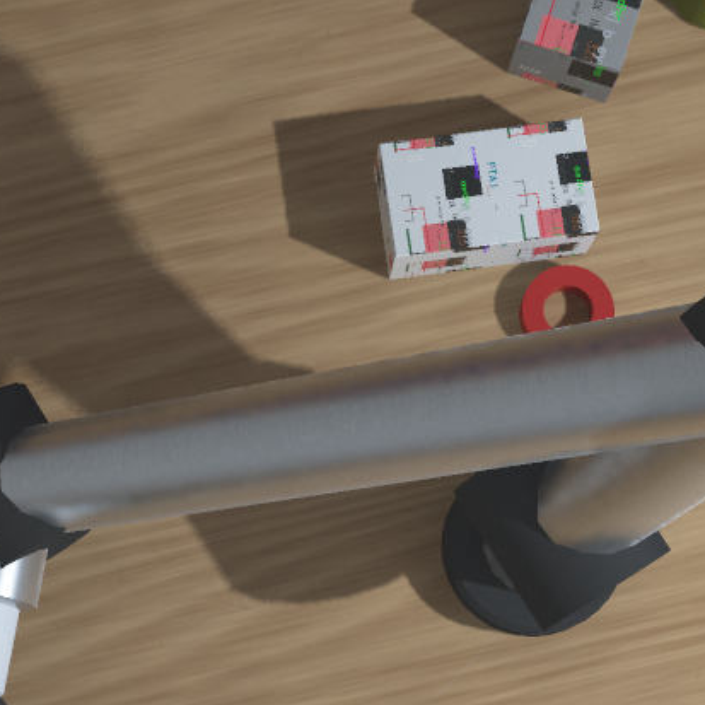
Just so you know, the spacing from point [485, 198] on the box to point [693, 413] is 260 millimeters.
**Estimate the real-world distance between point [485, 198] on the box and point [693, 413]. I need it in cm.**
26 cm

